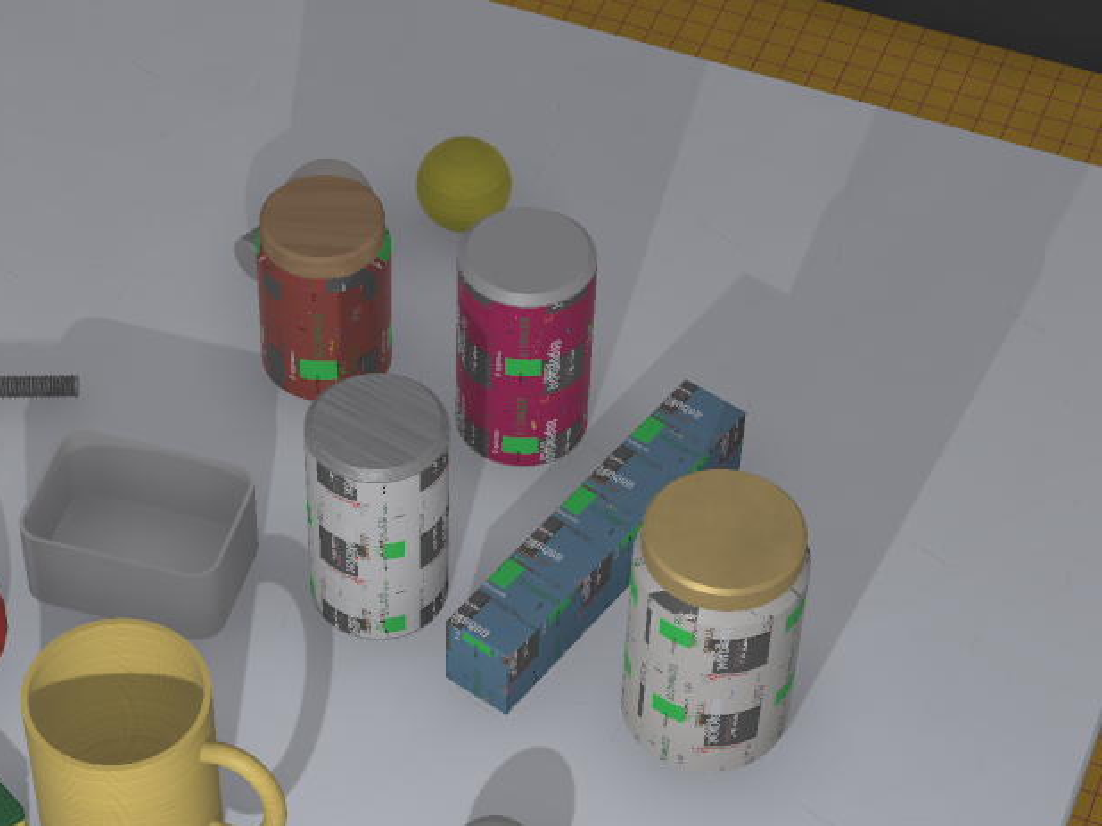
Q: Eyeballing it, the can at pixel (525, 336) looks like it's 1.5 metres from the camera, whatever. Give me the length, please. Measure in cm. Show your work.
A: Depth ≈ 149.6 cm
Edge pixels: (518, 466), (530, 208)
Span in the image = √((530 − 518)² + (466 − 208)²) = 258 px
Focal length ≈ 3090 px
Actual span = depth × span in the image / focal length = 149.6 × 258 / 3090 = 12.5 cm
